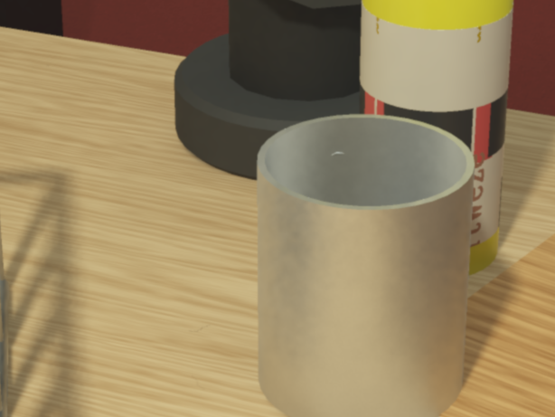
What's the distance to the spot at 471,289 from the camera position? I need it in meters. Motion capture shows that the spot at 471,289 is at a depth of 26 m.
That 26 m doesn't fit this picture. I'd estimate 0.887 m.
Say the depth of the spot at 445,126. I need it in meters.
Somewhere near 0.857 m.
